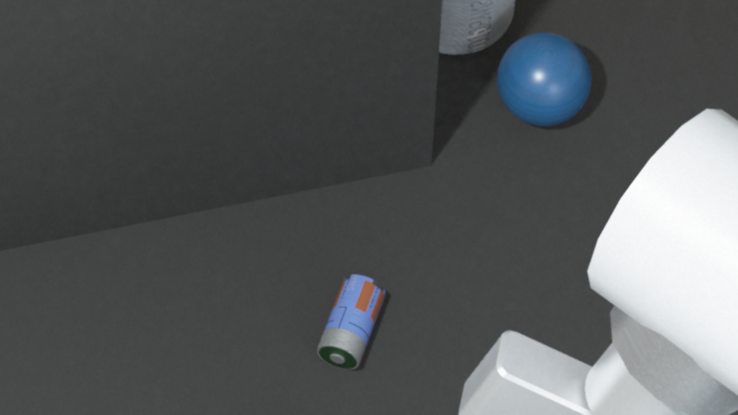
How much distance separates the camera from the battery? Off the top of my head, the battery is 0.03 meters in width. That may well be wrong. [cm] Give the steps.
Real size ≈ 2.5 cm
Opposite edges: (331, 314), (371, 329)
Size in pixels = √((371 - 331)² + (329 - 314)²) = 43 px
Focal length ≈ 3770 px
Distance = focal length · real size / size in pixels = 3770 · 2.5 / 43 = 219.2 cm
